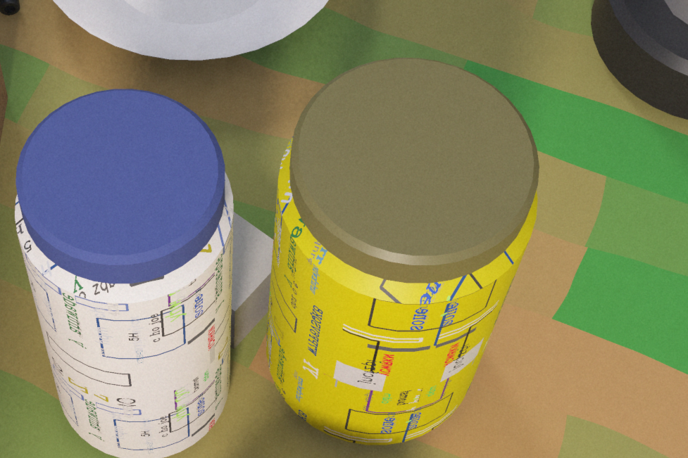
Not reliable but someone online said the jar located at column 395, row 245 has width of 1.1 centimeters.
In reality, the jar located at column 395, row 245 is 7.8 centimeters wide.
